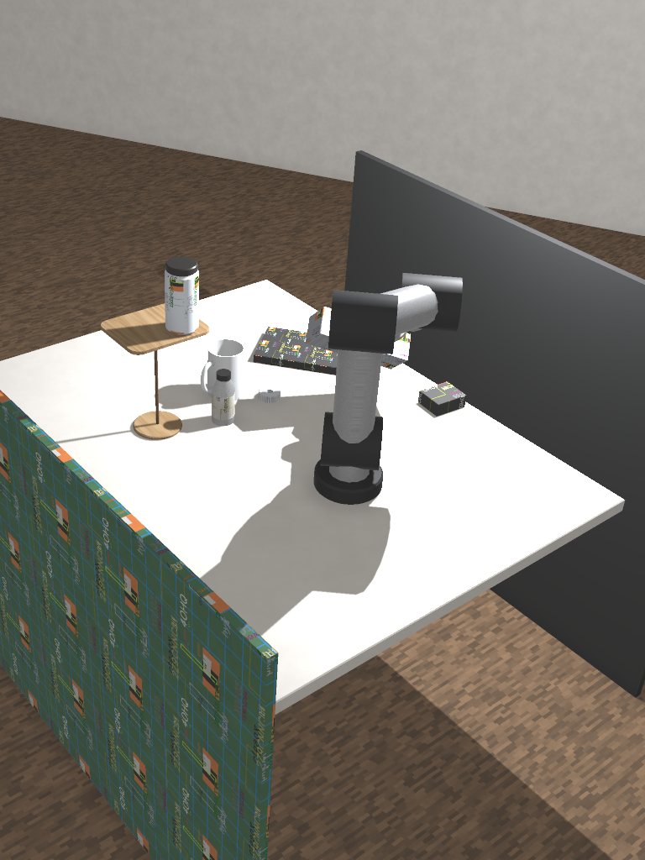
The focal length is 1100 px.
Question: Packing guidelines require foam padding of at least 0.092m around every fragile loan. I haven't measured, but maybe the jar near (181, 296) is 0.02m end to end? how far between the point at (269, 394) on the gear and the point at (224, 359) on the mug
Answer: Approximately 0.13m.

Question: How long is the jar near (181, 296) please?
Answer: Approximately 0.15m.

